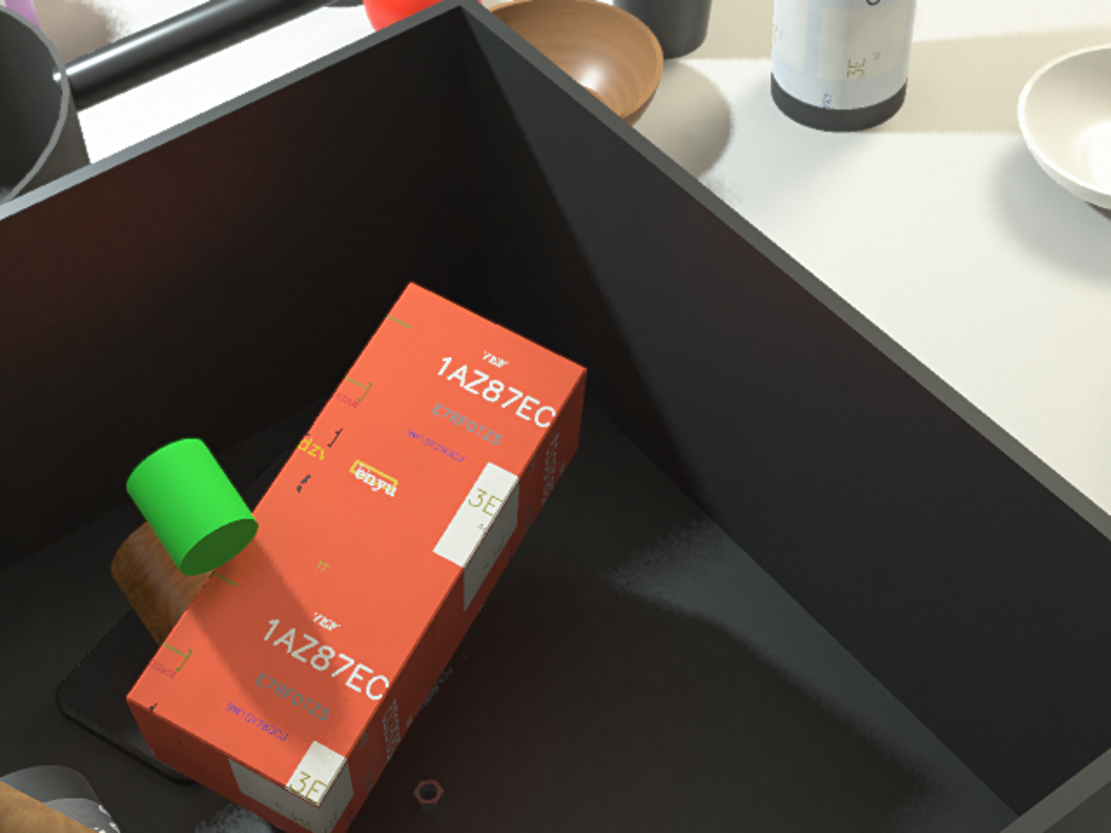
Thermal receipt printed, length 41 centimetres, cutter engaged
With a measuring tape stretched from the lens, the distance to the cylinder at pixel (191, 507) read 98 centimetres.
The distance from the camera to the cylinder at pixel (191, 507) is 98 centimetres.
